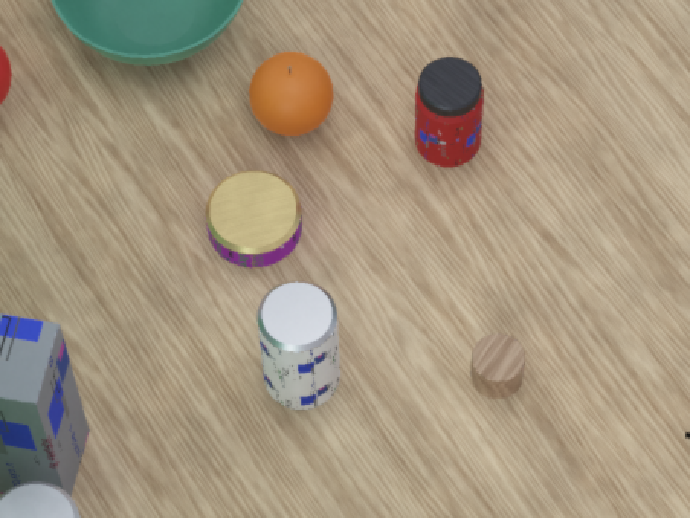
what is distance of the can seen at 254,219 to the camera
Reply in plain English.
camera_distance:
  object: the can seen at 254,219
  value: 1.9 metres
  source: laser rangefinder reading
Depth: 1.9 metres.
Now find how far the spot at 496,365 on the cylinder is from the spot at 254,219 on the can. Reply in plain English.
It comes to 0.24 metres.
